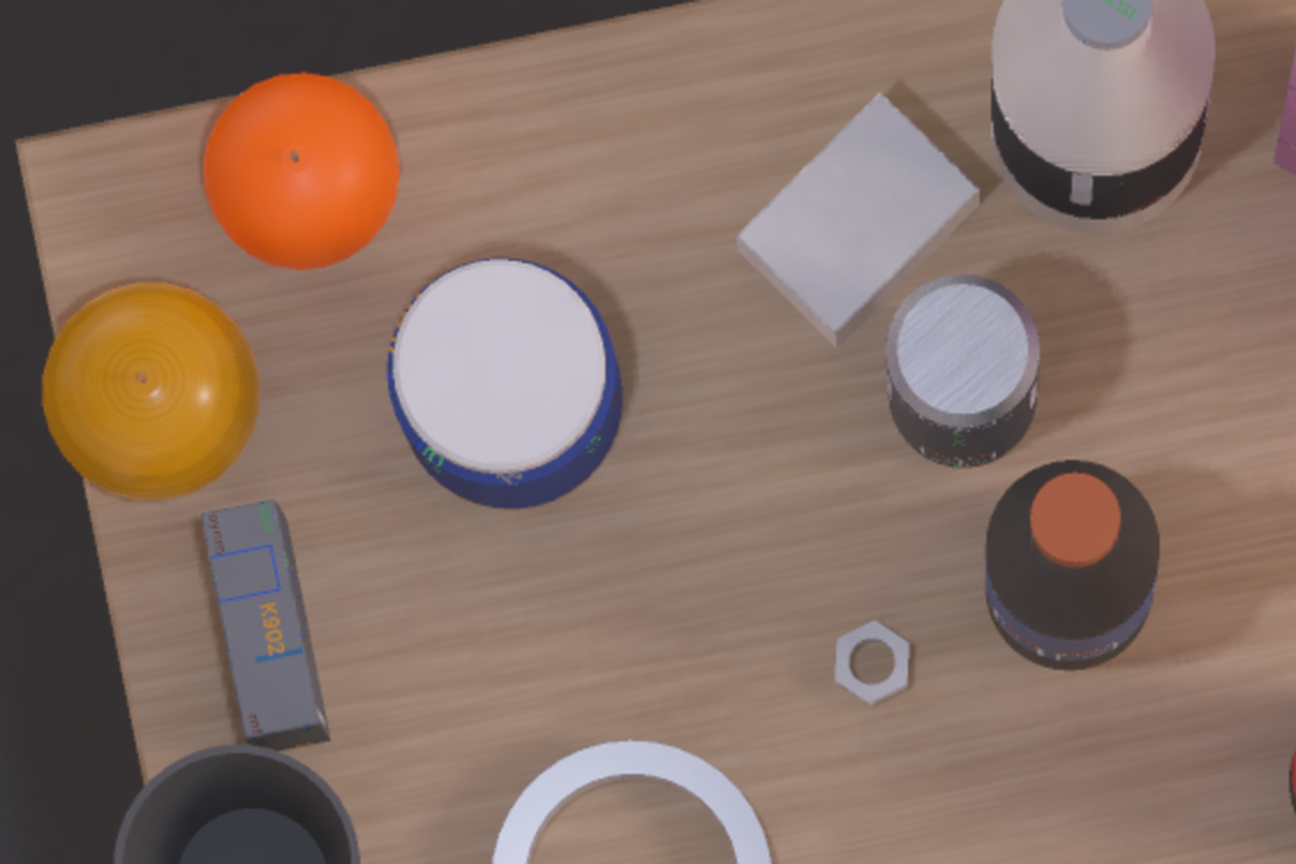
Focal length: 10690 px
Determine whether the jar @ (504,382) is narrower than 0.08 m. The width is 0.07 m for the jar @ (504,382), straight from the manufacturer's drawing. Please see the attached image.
yes
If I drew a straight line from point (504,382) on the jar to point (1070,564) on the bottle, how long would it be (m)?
It comes to 0.21 m.
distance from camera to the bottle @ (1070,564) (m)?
The depth is 3.2 m.
